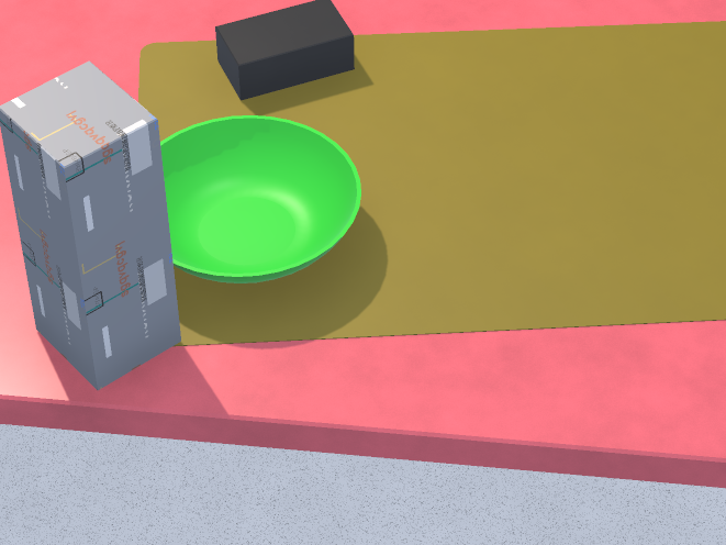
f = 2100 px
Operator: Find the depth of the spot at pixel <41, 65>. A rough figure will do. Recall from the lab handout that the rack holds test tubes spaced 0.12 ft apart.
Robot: About 5 ft from the camera.
